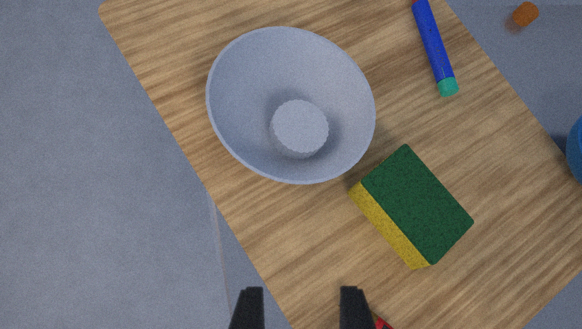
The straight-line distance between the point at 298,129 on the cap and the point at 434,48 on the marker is 18.4 centimetres.
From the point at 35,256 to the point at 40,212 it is 11.1 centimetres.
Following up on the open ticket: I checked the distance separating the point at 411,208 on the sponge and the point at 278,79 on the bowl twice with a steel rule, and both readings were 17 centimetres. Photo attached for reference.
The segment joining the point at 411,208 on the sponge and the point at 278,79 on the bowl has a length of 17 centimetres.
